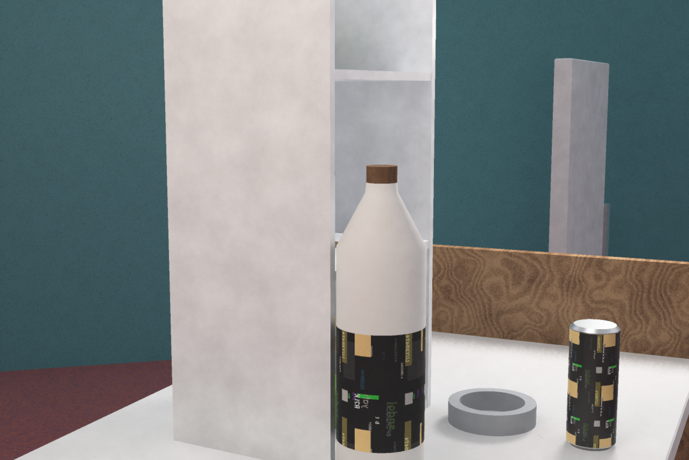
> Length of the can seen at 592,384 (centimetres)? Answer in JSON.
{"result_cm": 13.9}
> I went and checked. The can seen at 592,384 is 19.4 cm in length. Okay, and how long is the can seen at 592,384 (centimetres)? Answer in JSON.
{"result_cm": 19.4}
